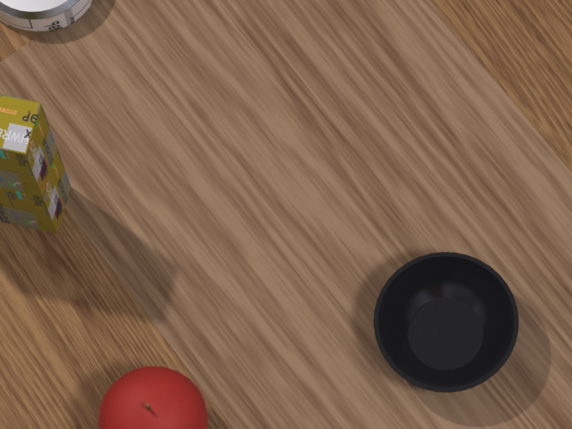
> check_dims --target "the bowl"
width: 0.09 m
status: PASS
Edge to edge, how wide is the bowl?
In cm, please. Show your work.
Physical size = 9.0 cm (as stated)
Answer: 9.0 cm
